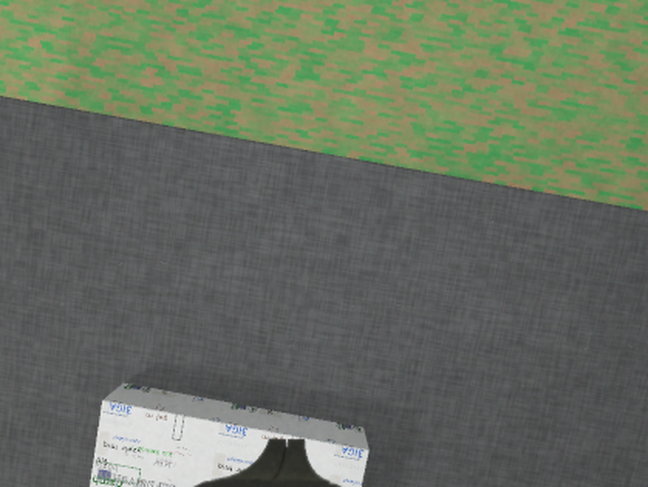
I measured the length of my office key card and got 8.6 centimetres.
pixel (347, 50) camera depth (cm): 103.5
